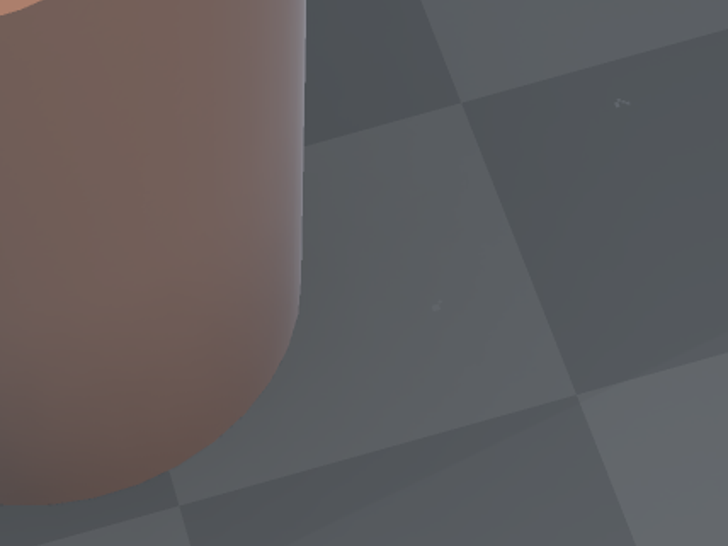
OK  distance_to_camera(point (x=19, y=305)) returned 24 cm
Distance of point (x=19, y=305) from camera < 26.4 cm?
yes
